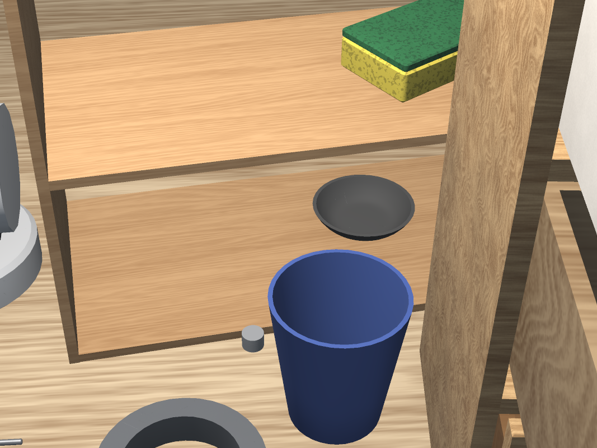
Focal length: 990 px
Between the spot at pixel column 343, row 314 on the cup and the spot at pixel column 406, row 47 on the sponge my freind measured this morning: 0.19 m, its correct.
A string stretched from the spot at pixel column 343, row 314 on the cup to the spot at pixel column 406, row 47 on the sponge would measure 0.19 m.
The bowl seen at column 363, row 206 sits 0.85 m from the camera.
